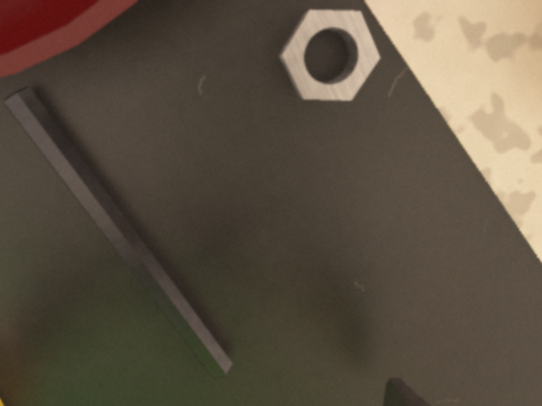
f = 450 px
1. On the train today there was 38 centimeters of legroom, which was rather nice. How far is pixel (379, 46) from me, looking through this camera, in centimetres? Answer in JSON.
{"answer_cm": 9.4}
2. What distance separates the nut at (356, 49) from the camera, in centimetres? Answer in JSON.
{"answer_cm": 8.8}
